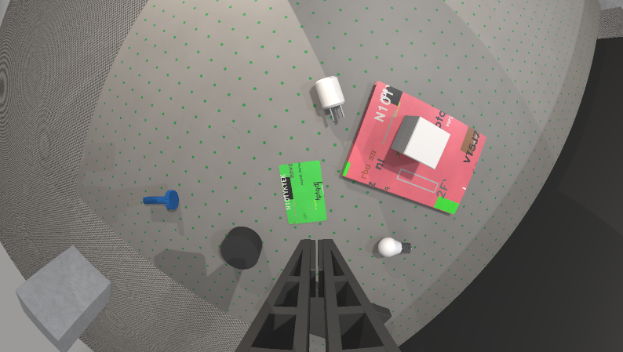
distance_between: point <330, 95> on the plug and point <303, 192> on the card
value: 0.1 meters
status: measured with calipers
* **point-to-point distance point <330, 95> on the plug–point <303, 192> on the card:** 0.1 meters
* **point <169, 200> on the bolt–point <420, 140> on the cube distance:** 0.252 meters
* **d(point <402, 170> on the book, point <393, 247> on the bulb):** 0.082 meters
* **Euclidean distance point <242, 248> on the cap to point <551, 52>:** 0.495 meters
